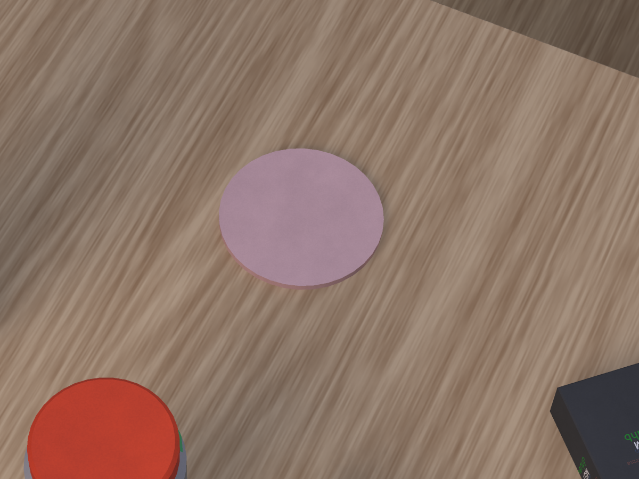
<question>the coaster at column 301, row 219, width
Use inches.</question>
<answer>3.6</answer>
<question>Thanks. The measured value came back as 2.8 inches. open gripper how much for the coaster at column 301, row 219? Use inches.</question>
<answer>2.8</answer>
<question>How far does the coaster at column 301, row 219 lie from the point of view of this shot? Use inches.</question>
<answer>32.6</answer>
